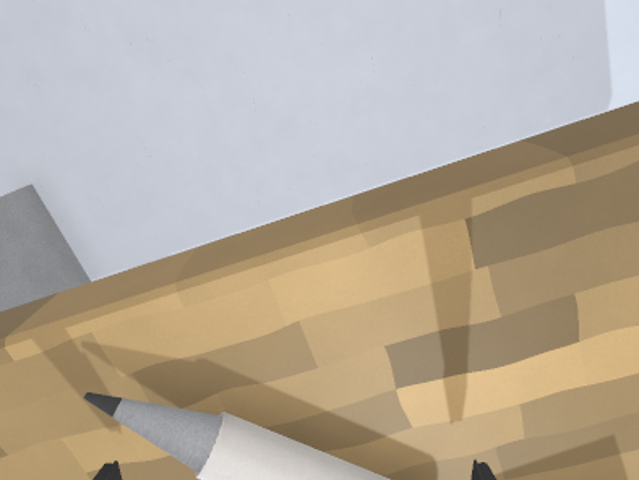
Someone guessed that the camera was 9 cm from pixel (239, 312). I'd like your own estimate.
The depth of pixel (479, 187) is 11 cm.
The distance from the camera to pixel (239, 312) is 12 cm.
